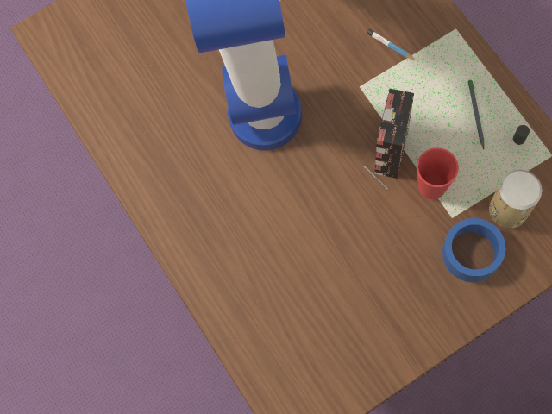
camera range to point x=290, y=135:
158 cm.
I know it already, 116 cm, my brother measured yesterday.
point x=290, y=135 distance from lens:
116 cm.
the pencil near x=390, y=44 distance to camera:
120 cm.
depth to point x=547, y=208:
112 cm.
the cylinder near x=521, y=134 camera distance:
112 cm.
